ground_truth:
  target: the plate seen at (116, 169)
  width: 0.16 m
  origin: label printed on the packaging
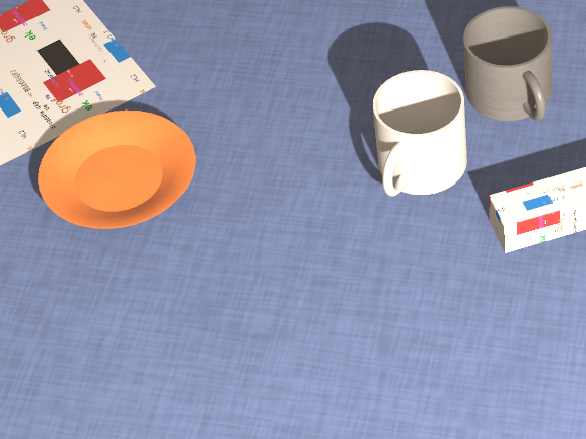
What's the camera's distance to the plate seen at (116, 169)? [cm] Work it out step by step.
True size = 16.0 cm, as given
Edge pixels: (42, 194), (191, 144)
Apparent size = sqrt((191 - 42)**2 + (194 - 144)**2) = 157 px
Focal length ~ 1910 px
Depth = focal length * true size / apparent size = 1910 * 16.0 / 157 = 194.6 cm
